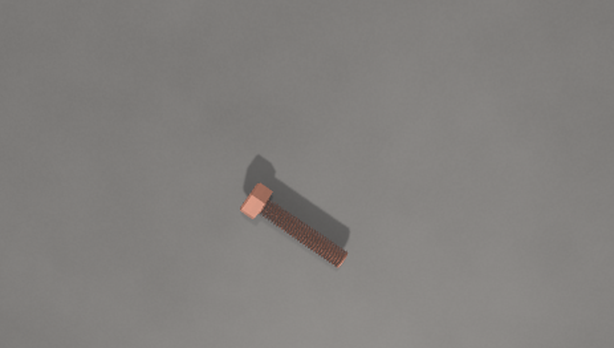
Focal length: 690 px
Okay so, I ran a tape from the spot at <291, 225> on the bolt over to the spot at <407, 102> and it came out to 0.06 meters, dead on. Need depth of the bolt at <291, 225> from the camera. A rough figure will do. 0.25 meters.
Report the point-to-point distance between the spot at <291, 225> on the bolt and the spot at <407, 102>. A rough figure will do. 0.06 meters.
